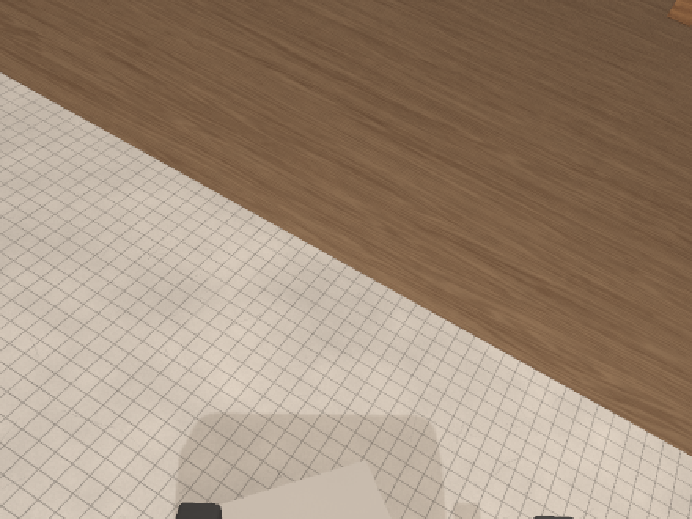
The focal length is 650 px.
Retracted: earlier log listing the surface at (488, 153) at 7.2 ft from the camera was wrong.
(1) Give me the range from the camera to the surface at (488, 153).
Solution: ~5.9 ft.
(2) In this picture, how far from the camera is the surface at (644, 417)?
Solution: ~4.2 ft.
